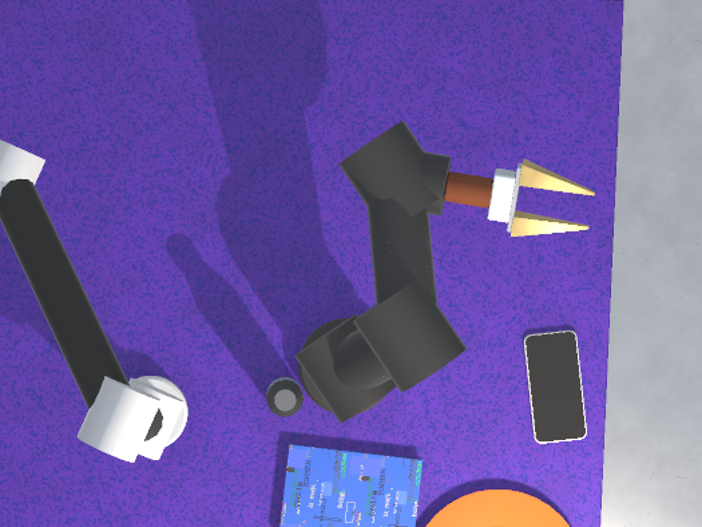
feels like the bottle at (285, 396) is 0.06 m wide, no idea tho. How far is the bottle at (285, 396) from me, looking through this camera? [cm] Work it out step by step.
Real size ≈ 4.9 cm
Opposite edges: (268, 397), (302, 397)
Apparent size = 302 - 268 = 34 px
Focal length ≈ 2360 px
Depth = focal length × real size / apparent size = 2360 × 4.9 / 34 = 340.1 cm
